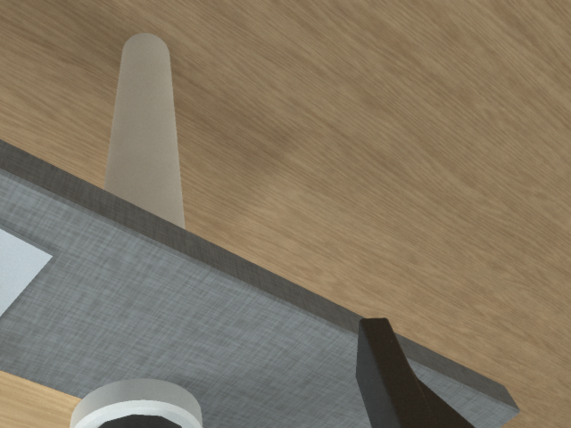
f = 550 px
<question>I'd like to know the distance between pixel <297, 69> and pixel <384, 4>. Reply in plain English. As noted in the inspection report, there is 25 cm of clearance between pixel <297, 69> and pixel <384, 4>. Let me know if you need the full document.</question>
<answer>25 cm</answer>
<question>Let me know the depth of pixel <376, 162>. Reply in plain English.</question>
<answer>156 cm from the camera.</answer>
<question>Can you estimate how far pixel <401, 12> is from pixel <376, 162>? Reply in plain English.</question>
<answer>I get 41 cm.</answer>
